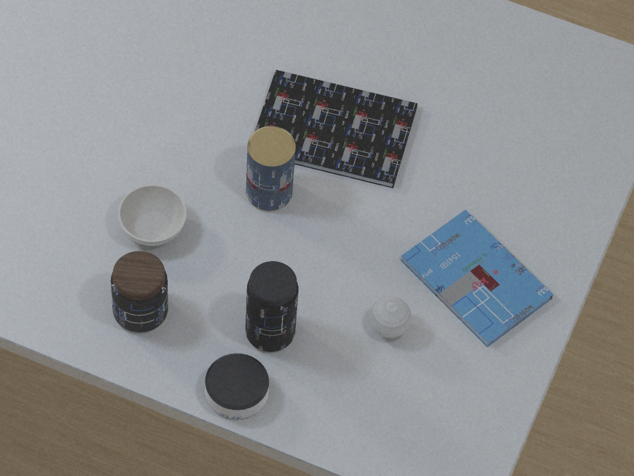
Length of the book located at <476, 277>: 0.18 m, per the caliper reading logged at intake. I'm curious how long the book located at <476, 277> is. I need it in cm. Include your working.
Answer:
Real size ≈ 18.0 cm (from the question)
No estimate is needed, so the answer is 18.0 cm.
